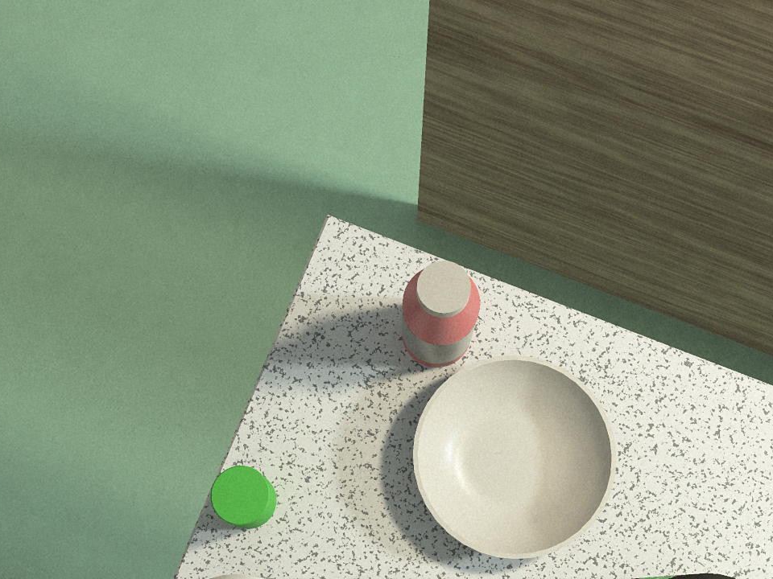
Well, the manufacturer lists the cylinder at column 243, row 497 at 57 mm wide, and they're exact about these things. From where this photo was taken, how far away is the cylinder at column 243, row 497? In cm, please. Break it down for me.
Actual size ≈ 5.7 cm (your figure)
Edges: (219, 474), (266, 521)
Apparent size = √((266 − 219)² + (521 − 474)²) = 66 px
Focal length ≈ 1350 px
Depth = focal length × actual size / apparent size = 1350 × 5.7 / 66 = 116.6 cm
